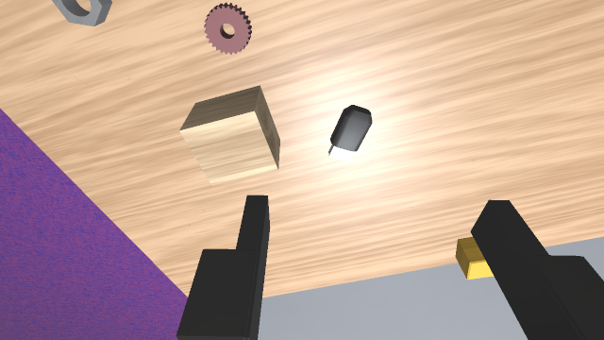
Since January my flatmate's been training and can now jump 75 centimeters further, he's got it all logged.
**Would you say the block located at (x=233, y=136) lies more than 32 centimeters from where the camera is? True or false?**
False

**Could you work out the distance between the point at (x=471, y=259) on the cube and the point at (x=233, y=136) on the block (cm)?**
Around 28.1 centimeters

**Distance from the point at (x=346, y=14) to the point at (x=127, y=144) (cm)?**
Around 20.5 centimeters

